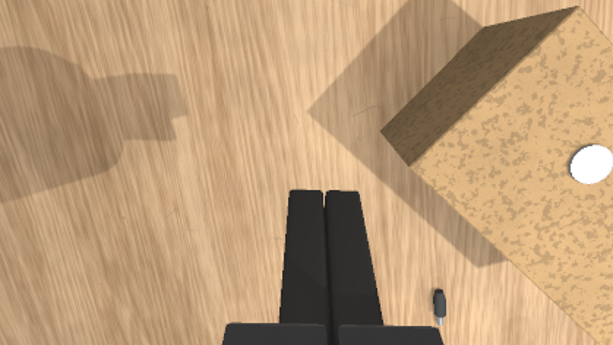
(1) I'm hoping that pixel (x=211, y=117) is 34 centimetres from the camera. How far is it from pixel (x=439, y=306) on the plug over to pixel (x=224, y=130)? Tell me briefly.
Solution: They're about 23.5 centimetres apart.
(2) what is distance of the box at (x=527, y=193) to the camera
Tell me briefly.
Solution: Roughly 17.7 centimetres from the viewpoint.
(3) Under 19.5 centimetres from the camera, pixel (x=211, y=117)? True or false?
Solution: false
